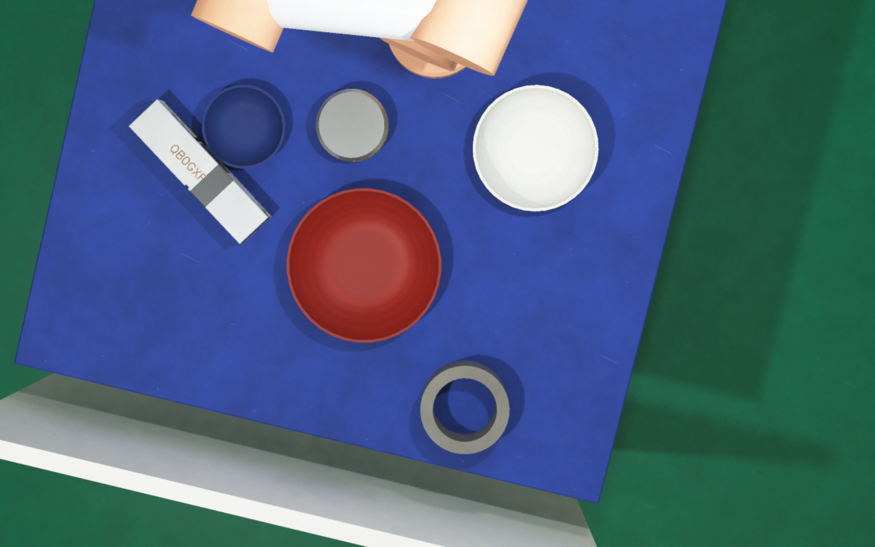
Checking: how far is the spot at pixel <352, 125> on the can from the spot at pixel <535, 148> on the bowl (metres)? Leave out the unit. 0.22
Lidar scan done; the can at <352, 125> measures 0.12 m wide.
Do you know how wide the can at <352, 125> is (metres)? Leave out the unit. 0.12
